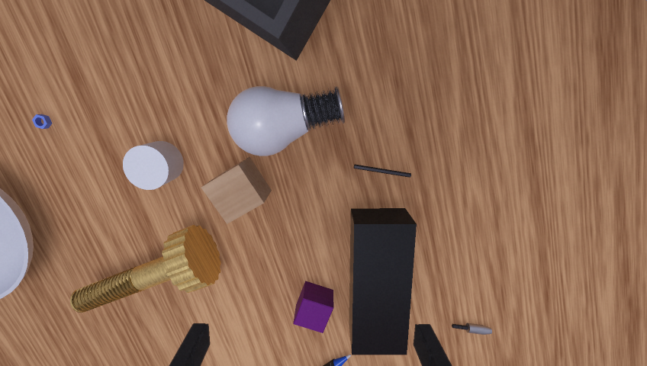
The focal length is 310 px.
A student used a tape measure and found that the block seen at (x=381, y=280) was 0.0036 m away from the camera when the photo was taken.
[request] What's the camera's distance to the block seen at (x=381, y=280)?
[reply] 0.0036 m can't be right. It looks like about 0.235 m.
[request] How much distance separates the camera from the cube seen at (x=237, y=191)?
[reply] roughly 0.22 m
